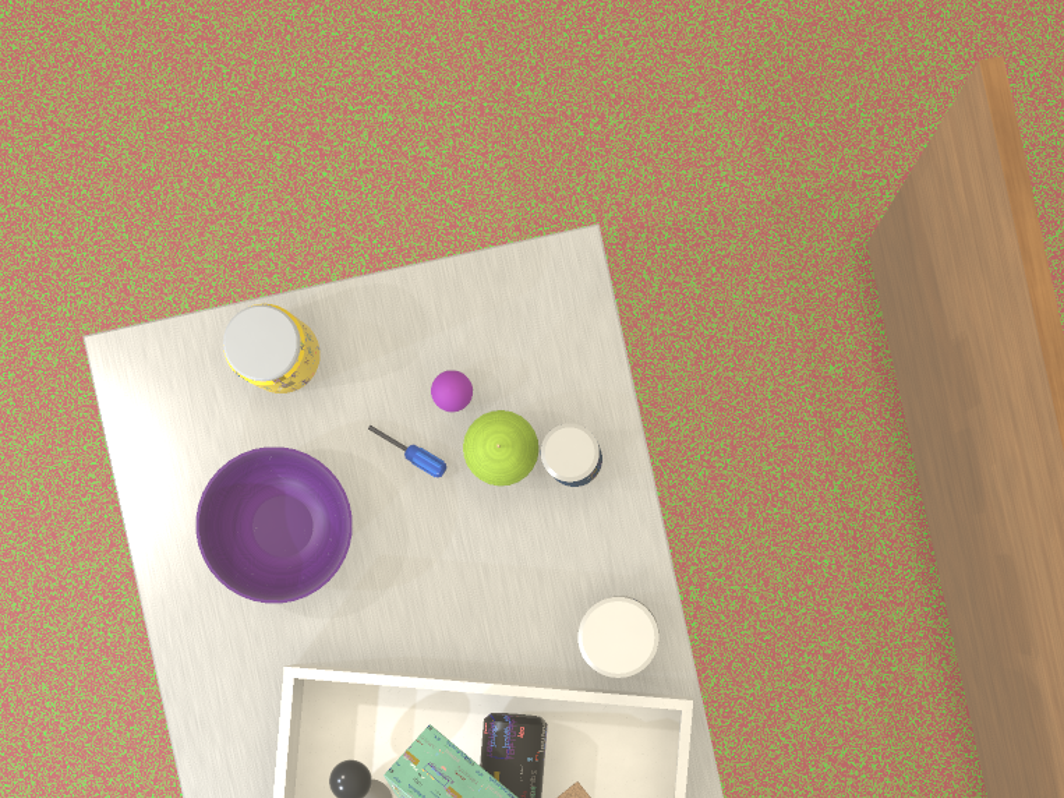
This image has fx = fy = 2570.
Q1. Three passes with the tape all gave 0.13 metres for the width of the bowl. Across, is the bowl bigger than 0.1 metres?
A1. yes

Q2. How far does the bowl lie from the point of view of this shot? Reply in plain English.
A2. 2.2 metres from the camera.

